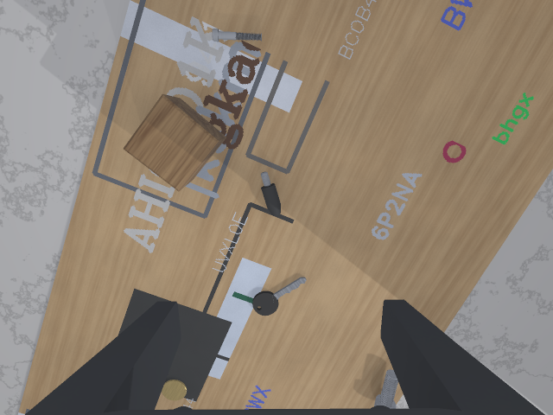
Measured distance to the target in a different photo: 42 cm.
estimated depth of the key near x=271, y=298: 27 cm.
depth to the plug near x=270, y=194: 23.7 cm.
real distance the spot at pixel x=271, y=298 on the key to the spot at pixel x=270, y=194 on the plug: 9.4 cm.
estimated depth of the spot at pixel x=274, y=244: 26 cm.
